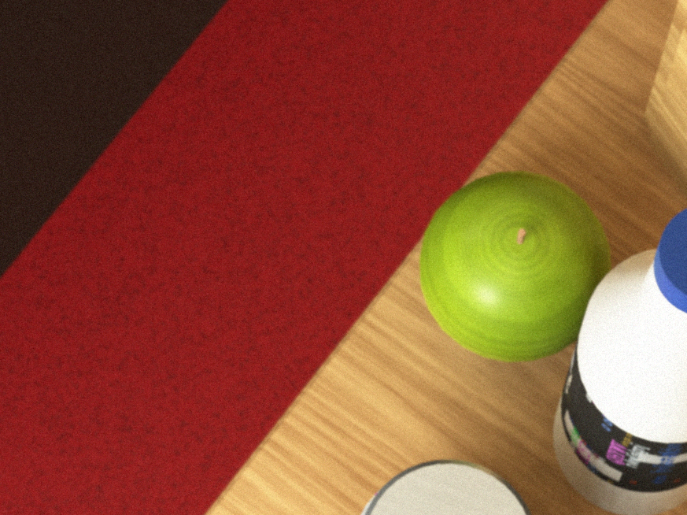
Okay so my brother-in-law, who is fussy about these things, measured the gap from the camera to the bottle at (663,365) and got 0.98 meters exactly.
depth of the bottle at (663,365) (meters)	0.98
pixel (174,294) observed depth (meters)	2.078
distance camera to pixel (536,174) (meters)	1.126
